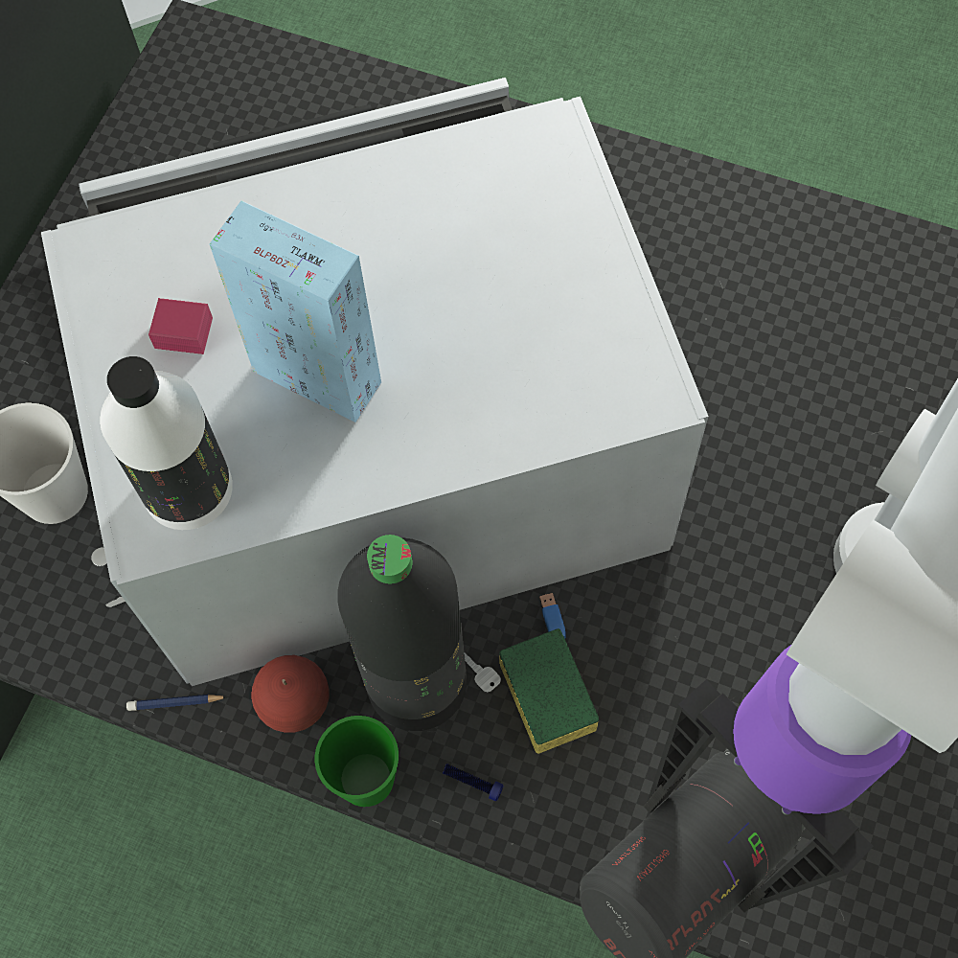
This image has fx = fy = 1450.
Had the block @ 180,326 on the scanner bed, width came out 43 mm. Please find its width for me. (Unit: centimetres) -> 4.3 centimetres
